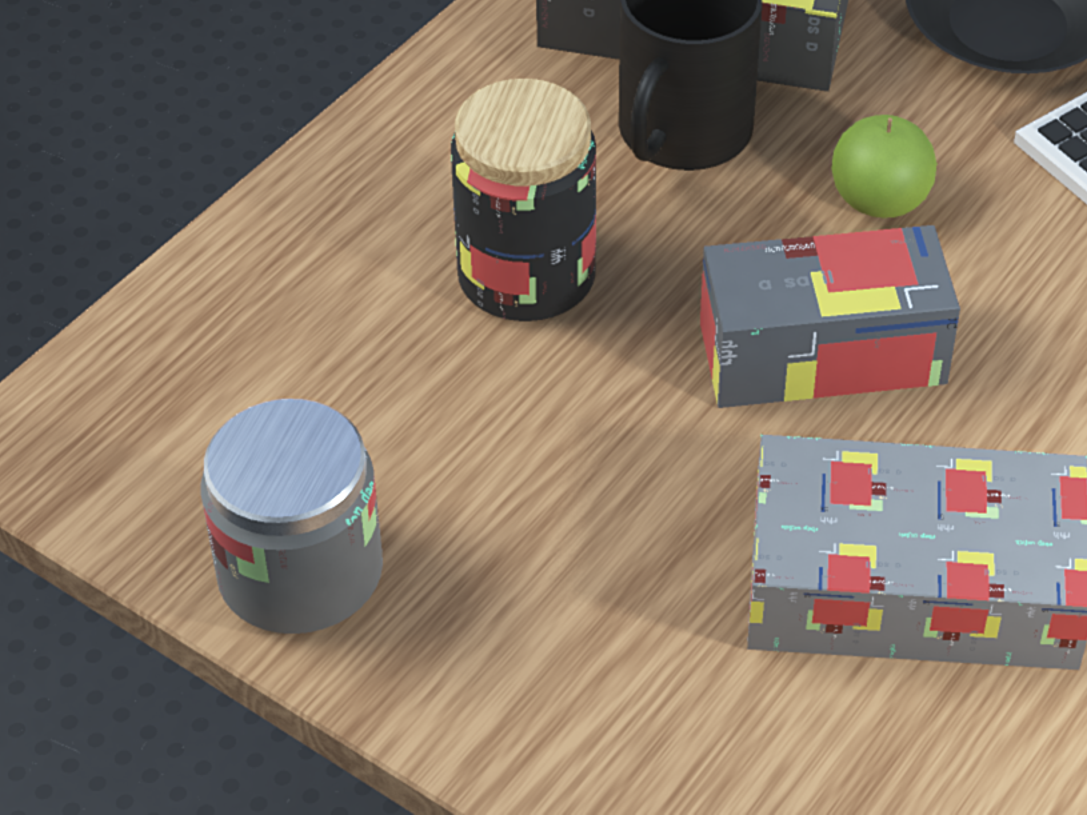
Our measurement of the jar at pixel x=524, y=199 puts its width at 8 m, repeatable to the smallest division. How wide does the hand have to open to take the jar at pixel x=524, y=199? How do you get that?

8 m can't be right, so I'll go by the picture.
Depth ≈ 138.4 cm
Edge pixels: (454, 200), (595, 200)
Size in the image = 595 - 454 = 141 px
Focal length ≈ 2460 px
True size = depth · size in the image / focal length = 138.4 · 141 / 2460 = 7.9 cm
